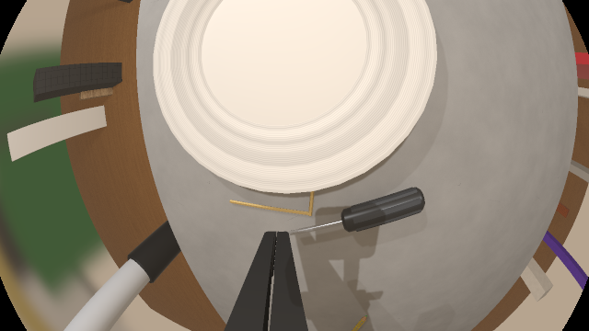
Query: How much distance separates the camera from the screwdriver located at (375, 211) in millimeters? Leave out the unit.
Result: 149
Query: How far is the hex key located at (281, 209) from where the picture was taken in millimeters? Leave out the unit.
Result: 186
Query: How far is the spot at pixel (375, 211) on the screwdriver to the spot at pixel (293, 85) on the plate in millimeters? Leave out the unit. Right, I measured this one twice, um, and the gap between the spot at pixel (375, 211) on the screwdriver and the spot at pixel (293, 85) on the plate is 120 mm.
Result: 120
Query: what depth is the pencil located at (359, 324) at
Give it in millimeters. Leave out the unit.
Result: 232
